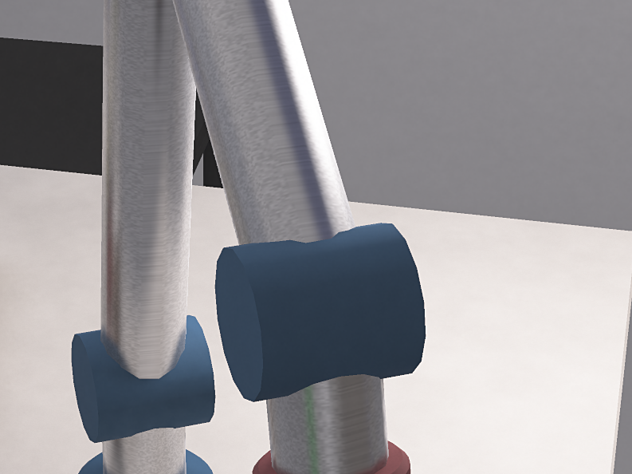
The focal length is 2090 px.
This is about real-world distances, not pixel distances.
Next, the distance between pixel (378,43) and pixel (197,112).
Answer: 1.354 m
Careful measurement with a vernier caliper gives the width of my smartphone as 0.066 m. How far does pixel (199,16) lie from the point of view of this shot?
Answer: 0.94 m
